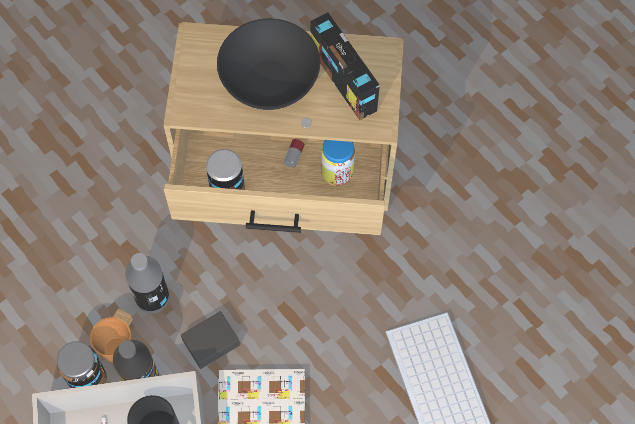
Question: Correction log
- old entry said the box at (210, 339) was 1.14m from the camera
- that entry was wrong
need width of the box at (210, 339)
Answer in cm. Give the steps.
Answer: Depth: about 227.2 cm
Opposite edges: (189, 352), (230, 327)
Size in the image = sqrt((230 - 189)^2 + (352 - 327)^2) = 48 px
Focal length: about 1170 px
True size = depth * size in the image / focal length = 227.2 * 48 / 1170 = 9.3 cm
